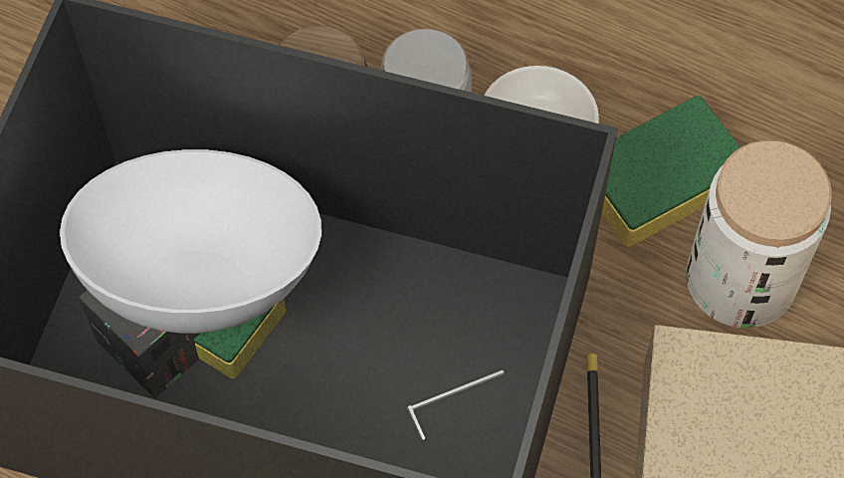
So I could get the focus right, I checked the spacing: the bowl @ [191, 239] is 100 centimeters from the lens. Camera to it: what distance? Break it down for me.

Distance ≈ 100.0 cm (as stated)
No estimate is needed, so the answer is 100.0 cm.
